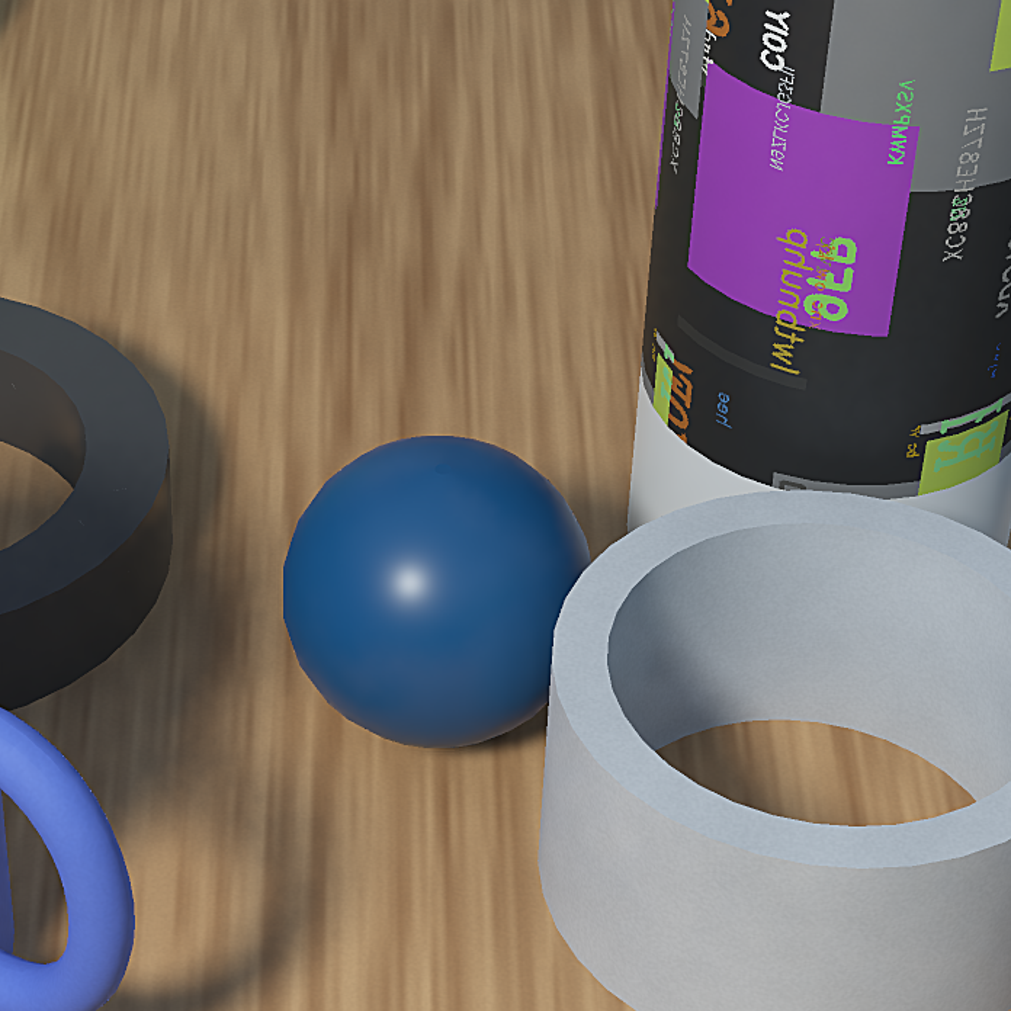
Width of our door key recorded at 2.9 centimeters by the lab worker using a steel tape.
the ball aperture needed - 5 centimeters
